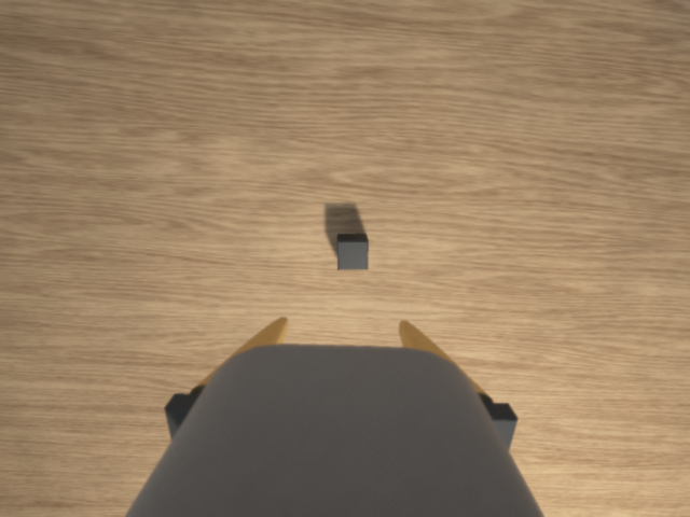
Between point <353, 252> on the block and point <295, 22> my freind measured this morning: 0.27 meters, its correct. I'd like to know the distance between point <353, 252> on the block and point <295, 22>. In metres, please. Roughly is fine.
0.27 meters

